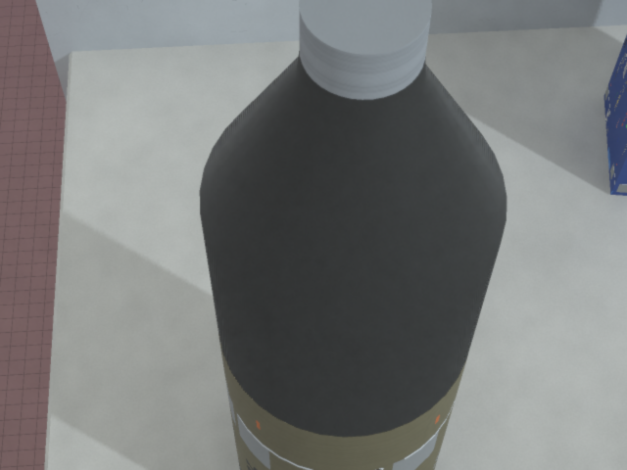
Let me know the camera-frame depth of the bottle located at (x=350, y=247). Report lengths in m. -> approx. 0.28 m
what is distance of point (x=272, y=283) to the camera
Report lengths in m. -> approx. 0.29 m
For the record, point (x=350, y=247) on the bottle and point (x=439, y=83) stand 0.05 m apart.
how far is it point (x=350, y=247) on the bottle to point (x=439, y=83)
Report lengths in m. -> 0.05 m
